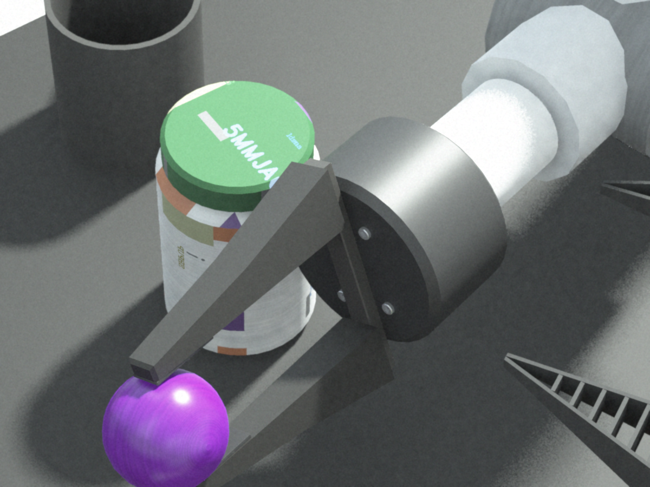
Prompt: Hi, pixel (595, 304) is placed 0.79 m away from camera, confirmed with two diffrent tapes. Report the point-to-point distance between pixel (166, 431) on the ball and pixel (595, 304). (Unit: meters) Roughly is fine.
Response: 0.28 m.

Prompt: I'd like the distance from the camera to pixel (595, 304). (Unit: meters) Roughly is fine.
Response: 0.79 m.

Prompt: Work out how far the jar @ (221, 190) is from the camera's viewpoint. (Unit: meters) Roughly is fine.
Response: 0.68 m.

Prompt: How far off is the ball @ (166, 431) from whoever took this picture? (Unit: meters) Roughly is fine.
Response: 0.57 m.

